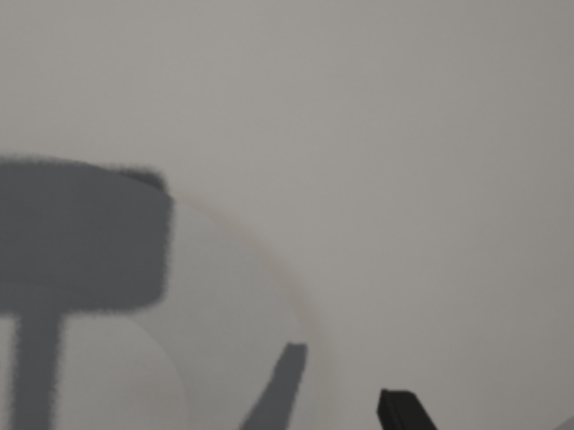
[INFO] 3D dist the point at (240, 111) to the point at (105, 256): 0.06 m
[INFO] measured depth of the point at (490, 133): 0.19 m
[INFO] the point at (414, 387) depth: 0.23 m
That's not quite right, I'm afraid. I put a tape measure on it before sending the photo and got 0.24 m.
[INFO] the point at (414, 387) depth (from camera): 0.24 m
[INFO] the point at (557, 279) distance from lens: 0.24 m
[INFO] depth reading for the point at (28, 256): 0.15 m
